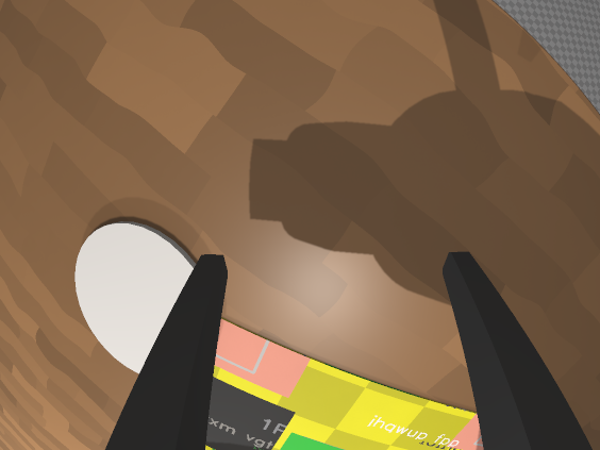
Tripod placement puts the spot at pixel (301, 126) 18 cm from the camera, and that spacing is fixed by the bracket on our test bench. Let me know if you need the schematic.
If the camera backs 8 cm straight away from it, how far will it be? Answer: Going by the figure you gave, it's 26 cm.
